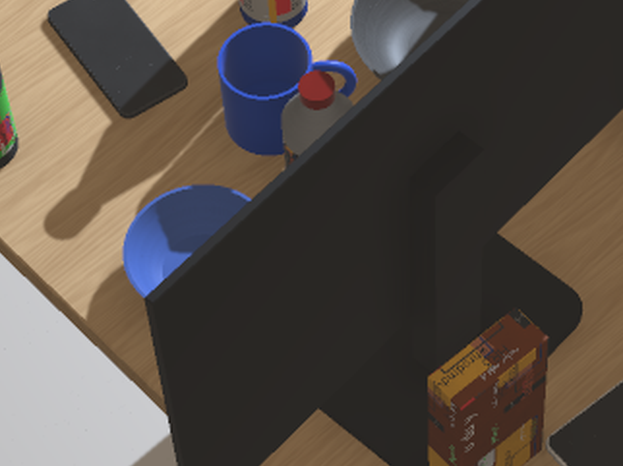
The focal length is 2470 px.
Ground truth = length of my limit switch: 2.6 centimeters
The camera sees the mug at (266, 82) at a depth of 219 centimeters.
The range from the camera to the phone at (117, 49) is 221 centimeters.
